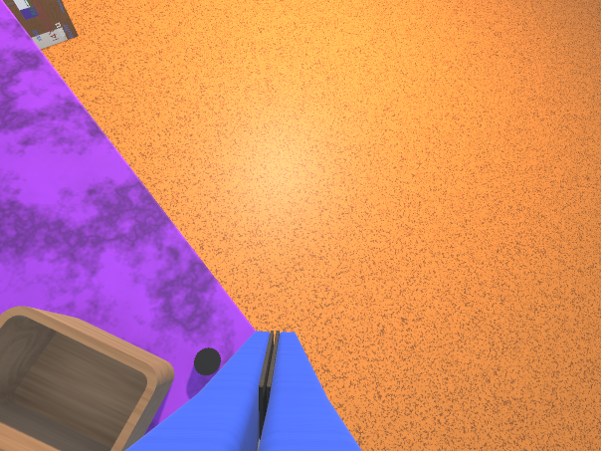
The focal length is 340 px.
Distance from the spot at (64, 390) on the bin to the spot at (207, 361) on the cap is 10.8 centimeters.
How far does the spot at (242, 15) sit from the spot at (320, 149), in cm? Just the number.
61.3

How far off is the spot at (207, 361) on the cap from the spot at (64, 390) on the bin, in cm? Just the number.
10.8

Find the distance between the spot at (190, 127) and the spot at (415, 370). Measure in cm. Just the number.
95.9

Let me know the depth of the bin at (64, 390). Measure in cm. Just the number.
25.7

